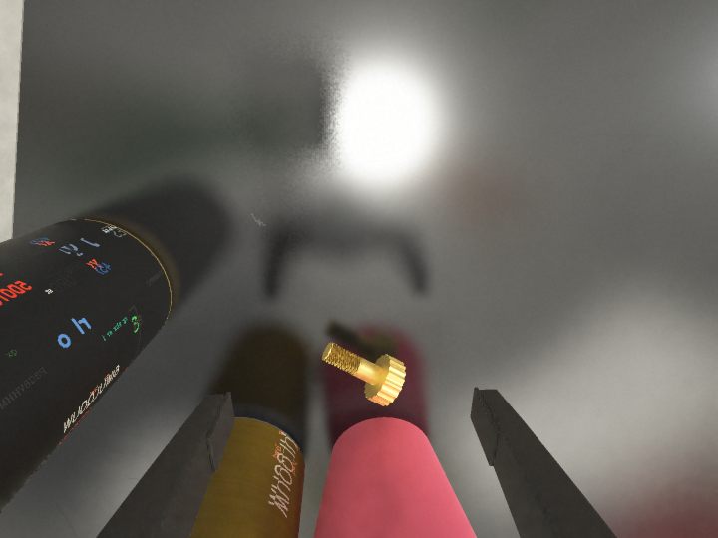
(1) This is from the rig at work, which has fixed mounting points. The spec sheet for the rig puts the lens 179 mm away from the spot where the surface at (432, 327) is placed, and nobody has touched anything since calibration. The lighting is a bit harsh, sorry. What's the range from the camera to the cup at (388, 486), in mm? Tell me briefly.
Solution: The camera depth at the cup at (388, 486) is 152mm.
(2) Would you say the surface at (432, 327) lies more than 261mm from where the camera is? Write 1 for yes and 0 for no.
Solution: 0
